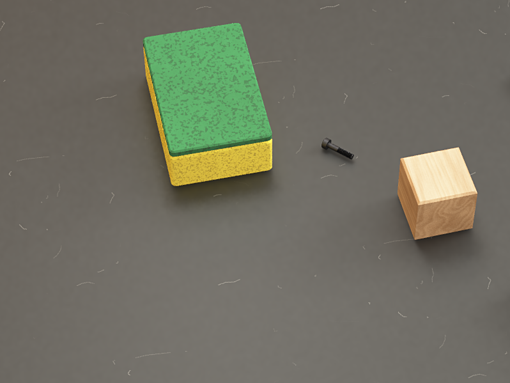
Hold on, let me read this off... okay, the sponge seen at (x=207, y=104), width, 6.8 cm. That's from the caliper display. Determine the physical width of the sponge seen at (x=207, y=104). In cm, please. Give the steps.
True span ≈ 6.8 cm (as stated)
There's nothing to calculate: the width is 6.8 cm.
